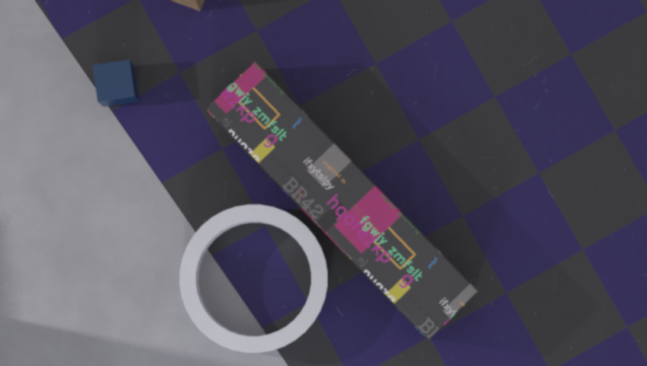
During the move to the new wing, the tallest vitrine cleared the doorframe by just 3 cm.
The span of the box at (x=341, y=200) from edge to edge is 5 cm.
